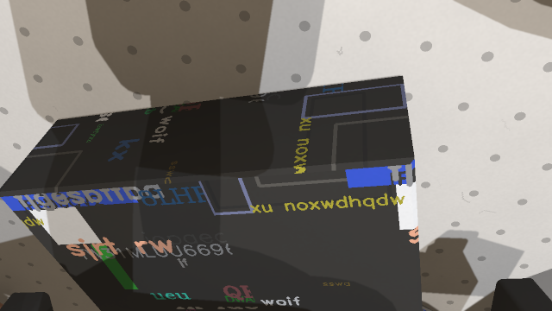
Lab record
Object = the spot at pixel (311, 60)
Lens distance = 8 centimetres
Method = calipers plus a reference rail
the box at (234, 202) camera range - 7 centimetres.
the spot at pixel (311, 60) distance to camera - 8 centimetres.
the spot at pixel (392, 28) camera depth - 7 centimetres.
